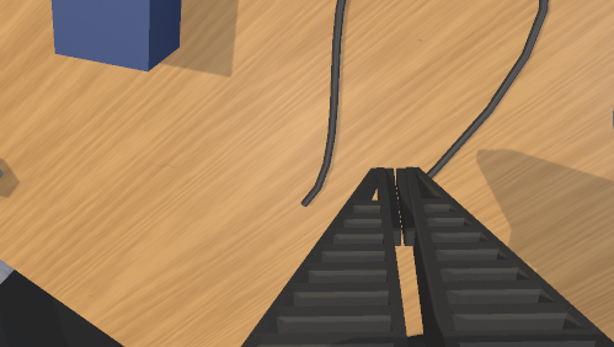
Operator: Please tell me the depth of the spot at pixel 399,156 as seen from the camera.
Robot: Approx. 20.4 centimetres
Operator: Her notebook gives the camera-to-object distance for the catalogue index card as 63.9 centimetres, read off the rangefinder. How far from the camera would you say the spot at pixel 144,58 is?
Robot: Approx. 16.2 centimetres
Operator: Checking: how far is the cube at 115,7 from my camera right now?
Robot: Approx. 15.5 centimetres
